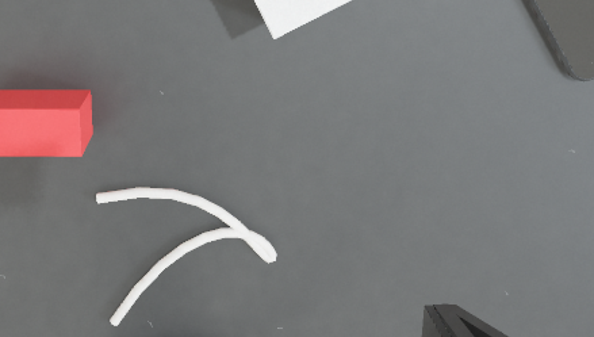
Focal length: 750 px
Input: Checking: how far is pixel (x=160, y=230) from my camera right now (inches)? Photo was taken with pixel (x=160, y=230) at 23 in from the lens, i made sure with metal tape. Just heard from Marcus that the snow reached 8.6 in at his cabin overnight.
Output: 23 in
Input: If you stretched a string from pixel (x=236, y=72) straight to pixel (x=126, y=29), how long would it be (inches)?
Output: Around 3.4 in
